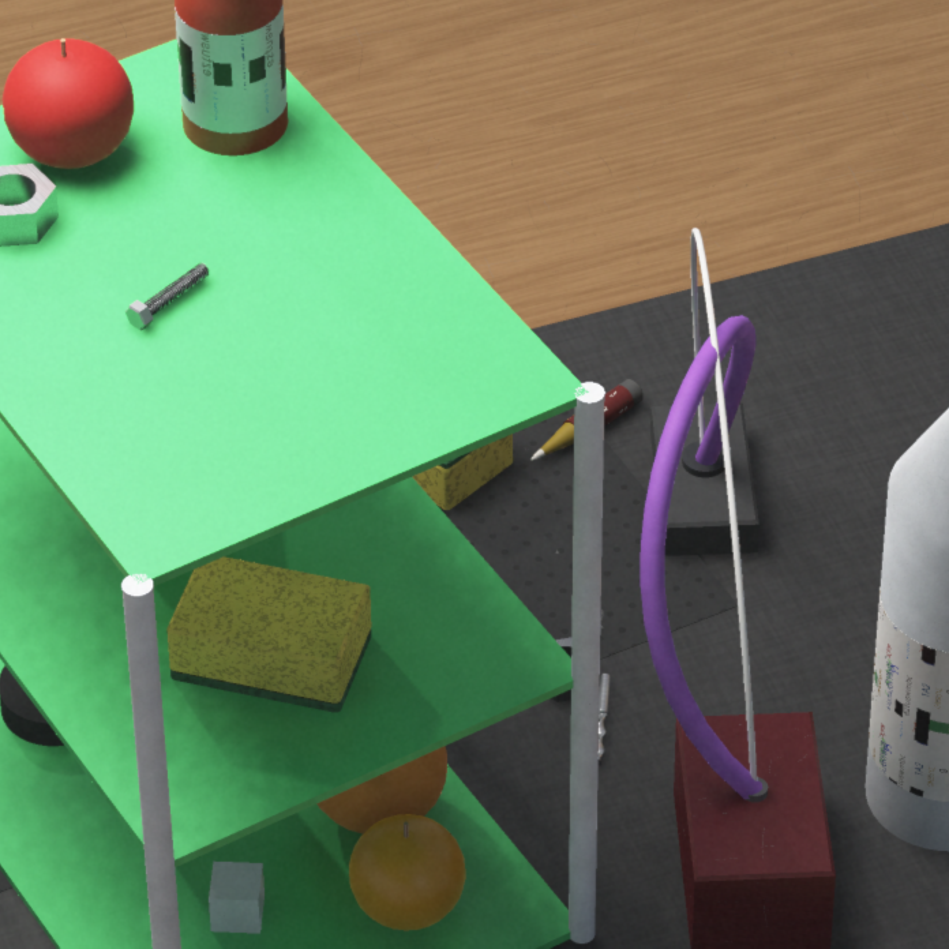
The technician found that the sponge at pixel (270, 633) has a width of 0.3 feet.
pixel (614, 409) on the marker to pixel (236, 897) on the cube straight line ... 2 feet
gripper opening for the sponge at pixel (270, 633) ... 0.3 feet
